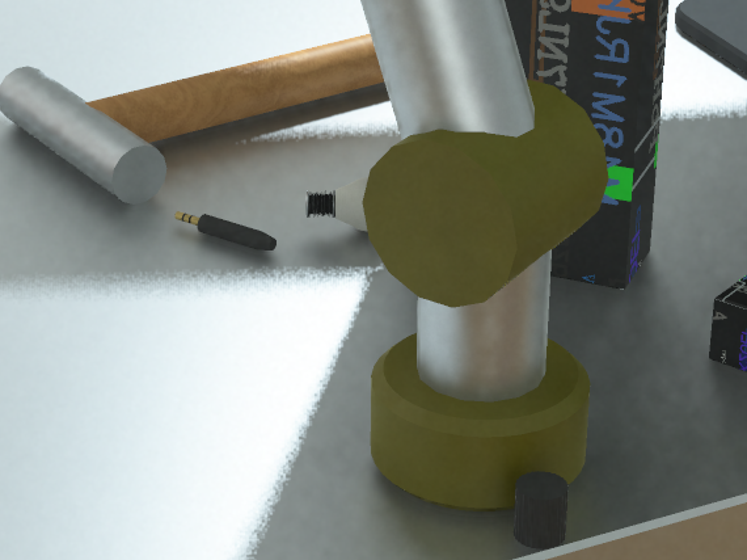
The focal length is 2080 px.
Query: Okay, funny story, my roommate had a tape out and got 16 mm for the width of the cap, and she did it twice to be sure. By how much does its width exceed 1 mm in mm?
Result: That would be 15 mm.
